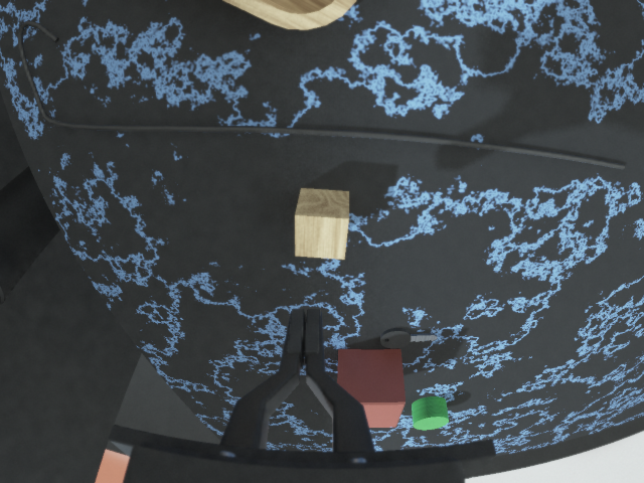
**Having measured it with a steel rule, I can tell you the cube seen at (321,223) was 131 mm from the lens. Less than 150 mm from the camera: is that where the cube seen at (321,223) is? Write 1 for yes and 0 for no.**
1

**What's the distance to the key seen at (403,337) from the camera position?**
202 mm.

